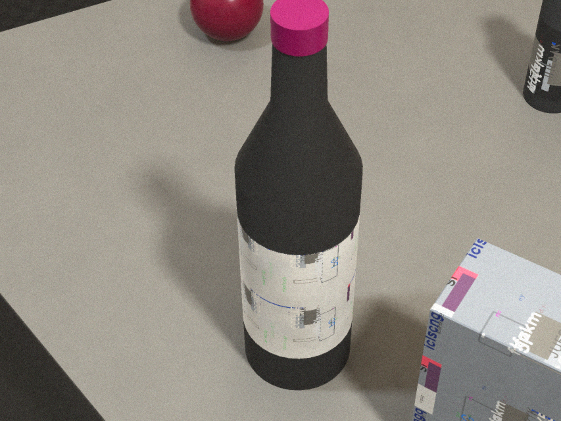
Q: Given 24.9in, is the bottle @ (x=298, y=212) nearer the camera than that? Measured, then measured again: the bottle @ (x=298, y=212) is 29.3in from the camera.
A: No
